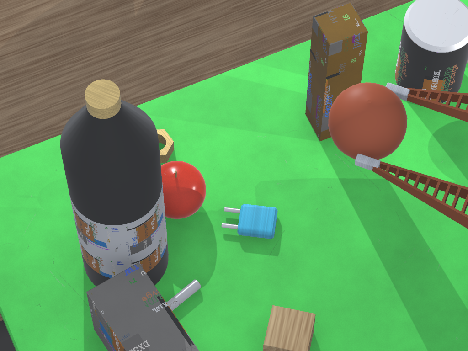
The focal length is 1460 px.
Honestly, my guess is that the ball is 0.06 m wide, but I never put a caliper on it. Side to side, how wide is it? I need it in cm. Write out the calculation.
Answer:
Depth ~ 122.3 cm
Endpoints: (328, 119), (406, 122)
Apparent size = sqrt((406 - 328)**2 + (122 - 119)**2) = 78 px
Real size = depth * apparent size / focal length = 122.3 * 78 / 1460 = 6.5 cm
